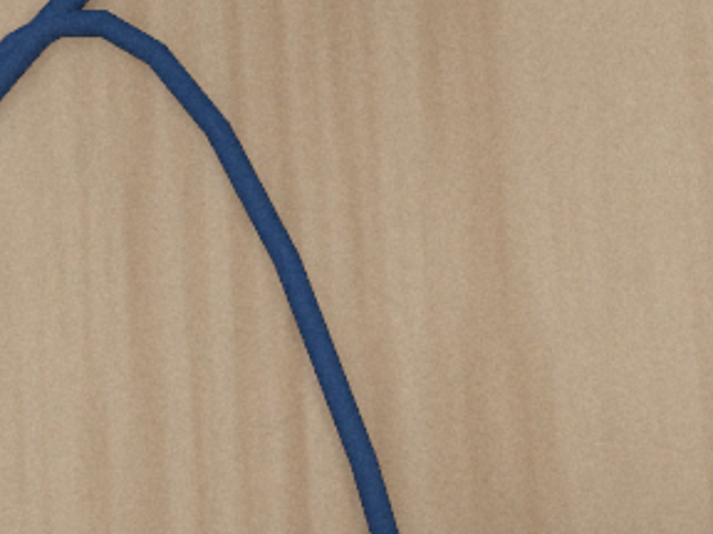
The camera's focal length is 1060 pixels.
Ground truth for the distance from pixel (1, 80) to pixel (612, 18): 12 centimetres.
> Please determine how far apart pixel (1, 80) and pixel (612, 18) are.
12 centimetres
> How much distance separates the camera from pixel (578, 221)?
20.9 centimetres
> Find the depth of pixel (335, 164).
21.5 centimetres
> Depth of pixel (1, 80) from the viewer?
21.8 centimetres
